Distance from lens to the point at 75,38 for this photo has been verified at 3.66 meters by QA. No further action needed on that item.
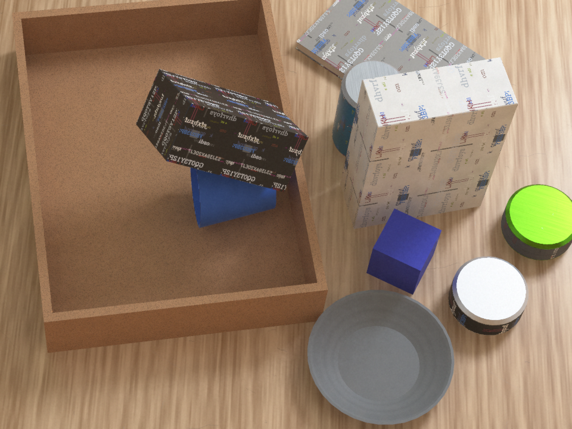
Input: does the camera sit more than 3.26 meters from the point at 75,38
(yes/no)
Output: yes
